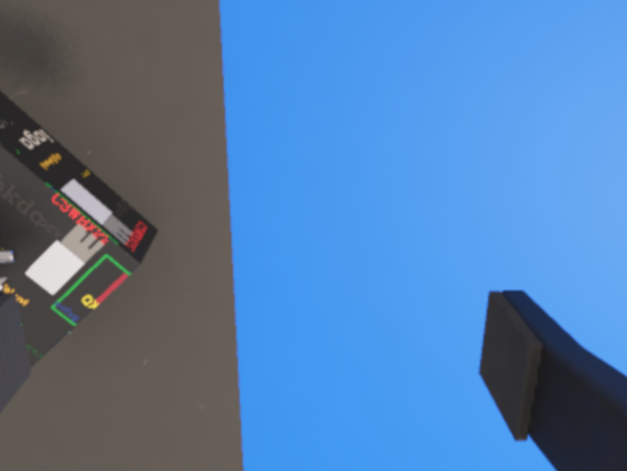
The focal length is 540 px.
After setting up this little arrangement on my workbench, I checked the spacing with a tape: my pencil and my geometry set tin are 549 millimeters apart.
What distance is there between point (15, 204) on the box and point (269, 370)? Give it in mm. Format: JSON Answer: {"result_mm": 154}
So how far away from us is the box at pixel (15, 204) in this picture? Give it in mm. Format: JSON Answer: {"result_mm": 206}
